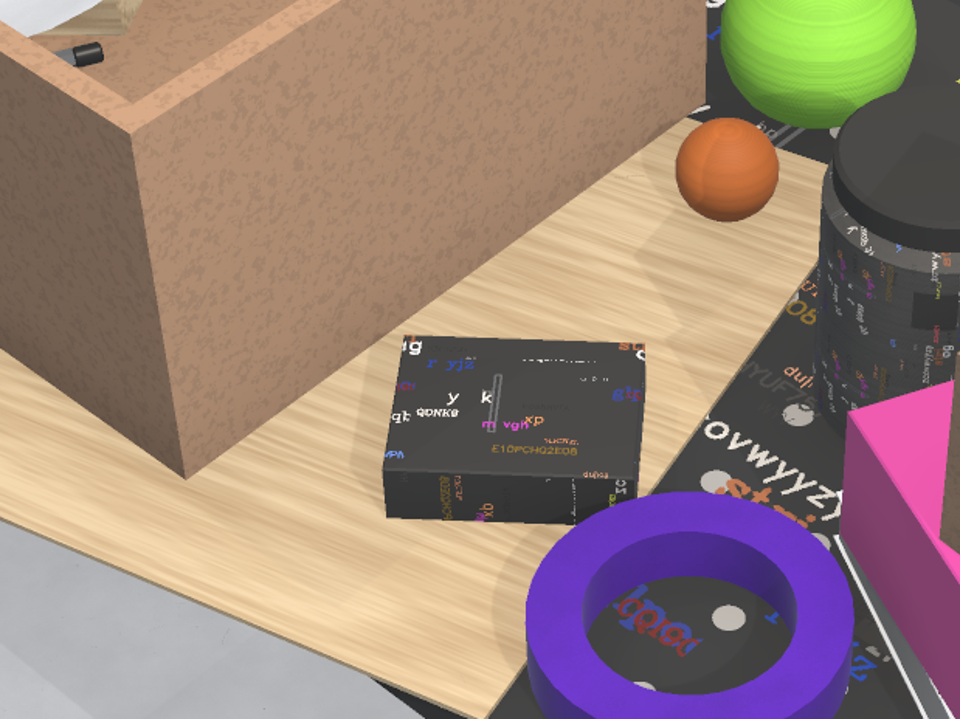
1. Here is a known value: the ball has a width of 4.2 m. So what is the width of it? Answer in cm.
About 4.2 cm, going by the photo. Is 4.2 m a typo?
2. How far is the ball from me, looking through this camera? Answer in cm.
120.1 cm
